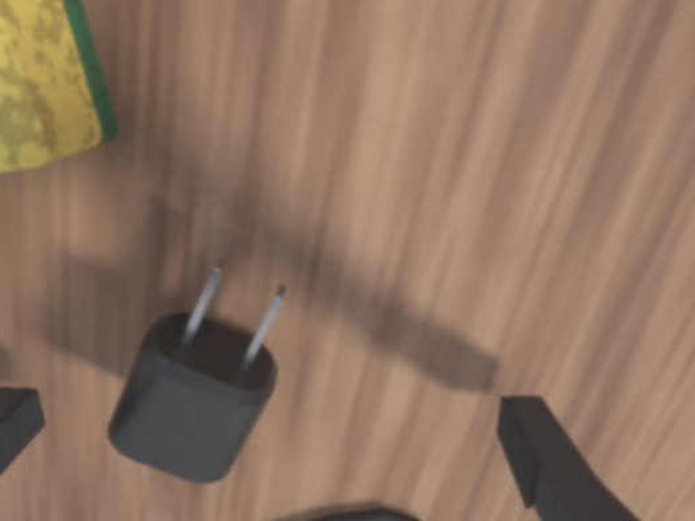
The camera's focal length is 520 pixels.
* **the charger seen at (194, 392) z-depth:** 9.8 centimetres
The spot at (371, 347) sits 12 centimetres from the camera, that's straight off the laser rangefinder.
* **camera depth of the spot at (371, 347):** 12 centimetres
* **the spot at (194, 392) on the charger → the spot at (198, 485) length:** 5.3 centimetres
